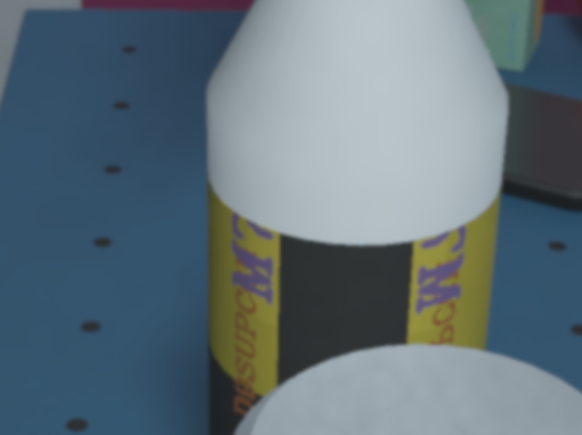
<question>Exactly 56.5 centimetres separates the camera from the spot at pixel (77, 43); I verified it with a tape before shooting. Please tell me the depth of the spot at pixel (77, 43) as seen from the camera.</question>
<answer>56.5 centimetres</answer>
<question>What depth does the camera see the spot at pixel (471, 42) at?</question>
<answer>29.2 centimetres</answer>
